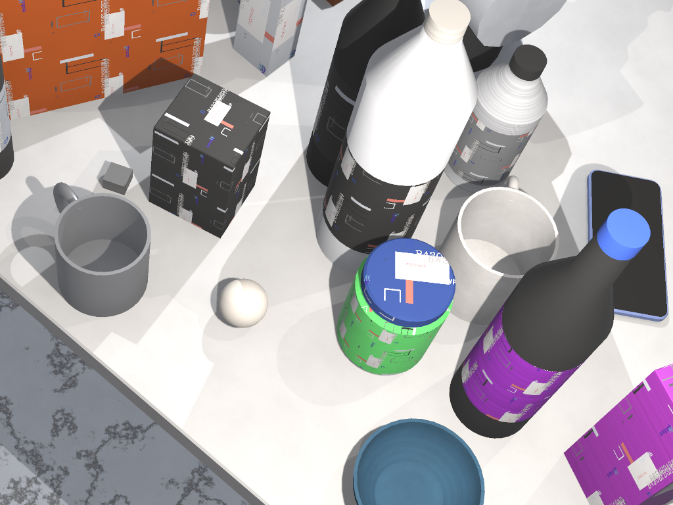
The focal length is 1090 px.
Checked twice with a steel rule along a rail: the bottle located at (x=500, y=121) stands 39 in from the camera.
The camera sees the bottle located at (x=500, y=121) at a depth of 39 in.
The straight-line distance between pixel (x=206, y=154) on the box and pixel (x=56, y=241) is 6 in.
